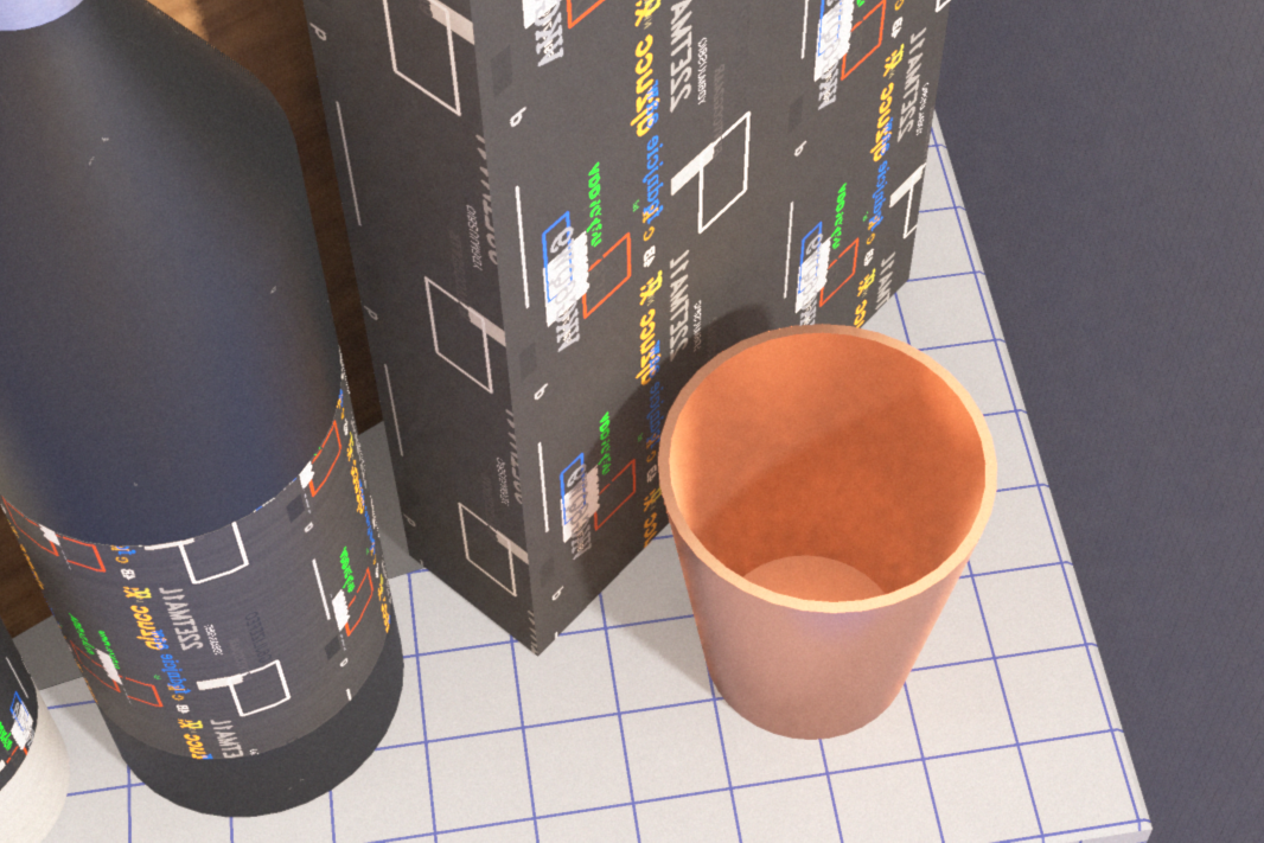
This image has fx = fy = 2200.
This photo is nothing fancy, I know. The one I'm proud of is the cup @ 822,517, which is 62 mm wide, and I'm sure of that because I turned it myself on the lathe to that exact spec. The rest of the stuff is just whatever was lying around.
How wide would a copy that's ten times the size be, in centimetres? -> 62 centimetres
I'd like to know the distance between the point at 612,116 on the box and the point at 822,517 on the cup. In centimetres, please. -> approximately 14.4 centimetres
